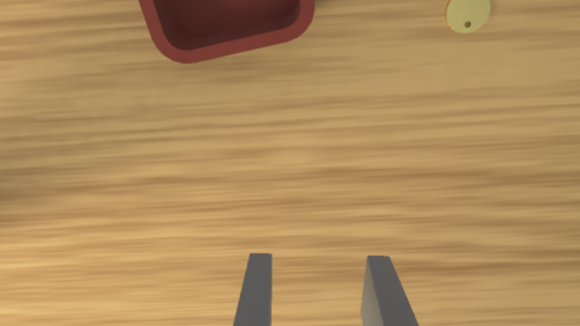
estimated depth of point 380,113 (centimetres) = 34.9
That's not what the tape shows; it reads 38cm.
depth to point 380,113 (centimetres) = 38
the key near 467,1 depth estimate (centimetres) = 33.9
